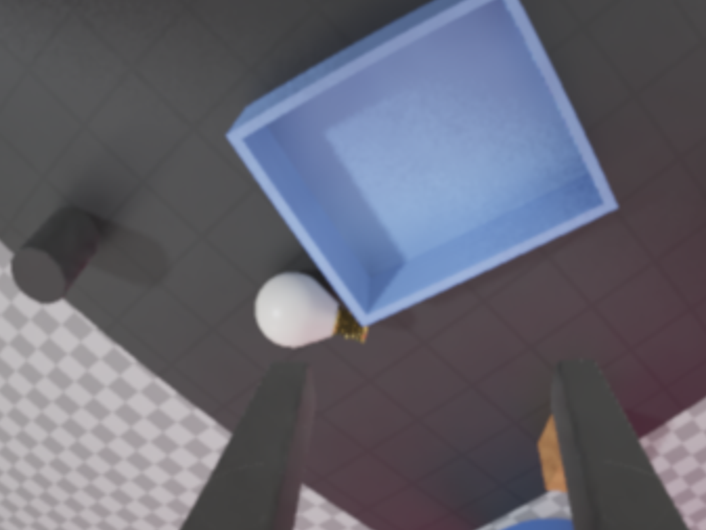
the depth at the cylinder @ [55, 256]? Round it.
Approximately 9 inches.

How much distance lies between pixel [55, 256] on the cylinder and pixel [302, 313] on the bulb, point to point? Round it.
Approximately 3 inches.

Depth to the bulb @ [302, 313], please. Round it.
Approximately 9 inches.

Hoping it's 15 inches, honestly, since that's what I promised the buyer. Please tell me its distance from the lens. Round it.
Approximately 9 inches.

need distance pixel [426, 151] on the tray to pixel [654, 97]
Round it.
Approximately 3 inches.

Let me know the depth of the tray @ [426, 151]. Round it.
Approximately 9 inches.

